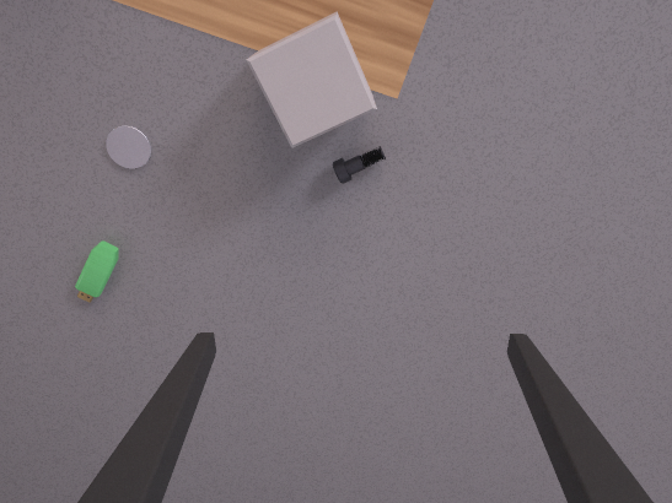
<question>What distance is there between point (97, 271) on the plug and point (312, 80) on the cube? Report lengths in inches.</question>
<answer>6.6 in</answer>
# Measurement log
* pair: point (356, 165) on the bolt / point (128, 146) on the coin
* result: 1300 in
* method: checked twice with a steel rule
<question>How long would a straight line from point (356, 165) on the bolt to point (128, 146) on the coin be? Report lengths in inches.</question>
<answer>That 1300 in doesn't fit this picture. I'd estimate 4.6 in.</answer>
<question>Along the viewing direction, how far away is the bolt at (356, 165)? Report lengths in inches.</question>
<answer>10.2 in</answer>
